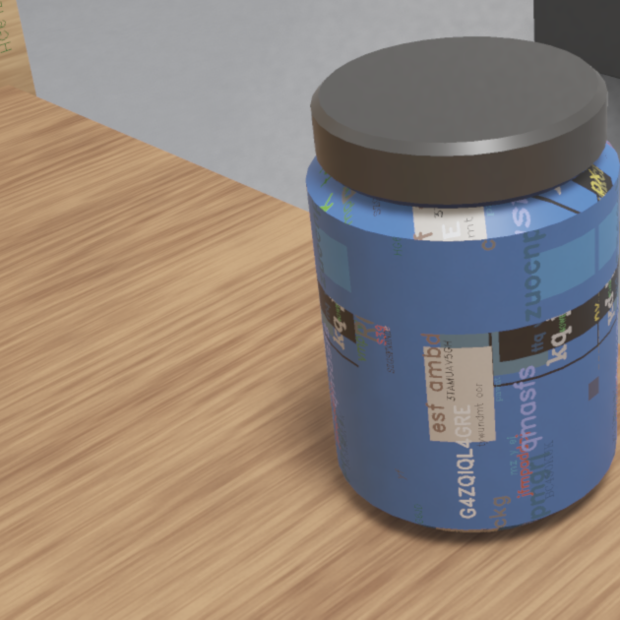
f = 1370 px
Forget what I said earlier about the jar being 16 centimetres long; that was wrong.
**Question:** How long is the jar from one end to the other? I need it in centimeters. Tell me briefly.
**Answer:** It measures roughly 11.7 cm.

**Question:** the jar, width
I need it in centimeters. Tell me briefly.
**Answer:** Around 6.9 cm across.

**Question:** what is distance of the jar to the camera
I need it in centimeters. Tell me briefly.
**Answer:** Depth: 28.7 cm.

